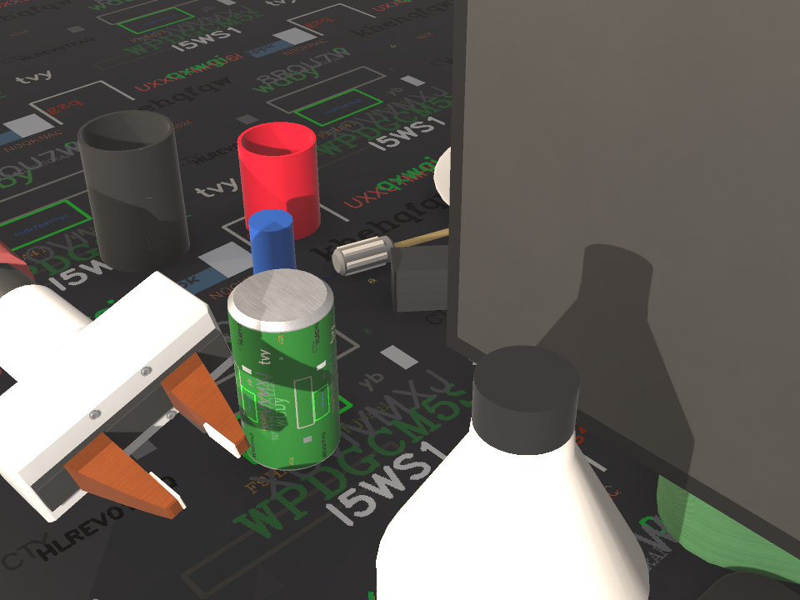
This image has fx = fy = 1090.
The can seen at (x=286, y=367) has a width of 6.4 cm.
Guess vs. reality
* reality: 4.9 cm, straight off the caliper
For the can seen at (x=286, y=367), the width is 4.9 cm.
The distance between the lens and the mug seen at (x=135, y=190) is 66.8 cm.
